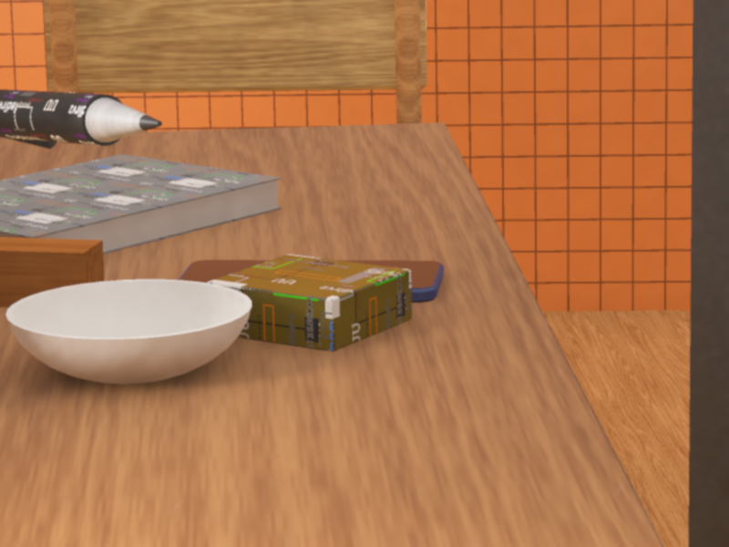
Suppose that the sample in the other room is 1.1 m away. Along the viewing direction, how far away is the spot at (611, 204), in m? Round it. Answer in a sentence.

The camera is 4.03 m from the spot at (611, 204).

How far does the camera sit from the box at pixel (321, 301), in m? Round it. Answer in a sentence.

Its depth is about 1.33 m.

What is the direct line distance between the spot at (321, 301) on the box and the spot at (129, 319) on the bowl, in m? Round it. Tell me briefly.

Just about 0.1 m.

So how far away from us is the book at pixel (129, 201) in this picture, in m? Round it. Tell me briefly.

About 1.62 m from the camera.

